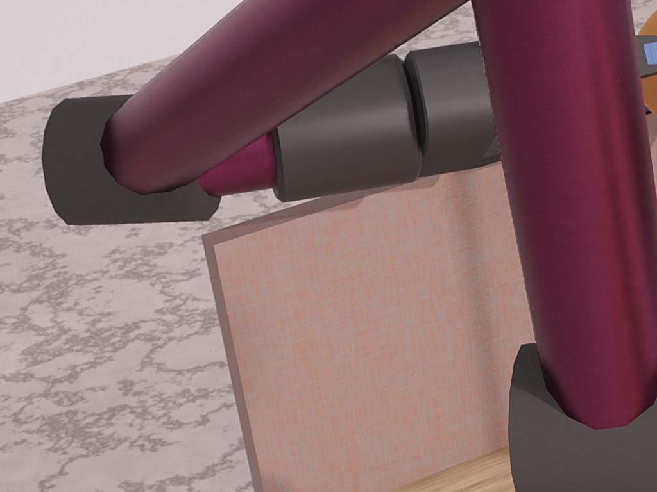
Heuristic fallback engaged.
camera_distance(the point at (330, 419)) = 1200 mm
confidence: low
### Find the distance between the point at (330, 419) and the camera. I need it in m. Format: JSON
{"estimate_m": 0.998}

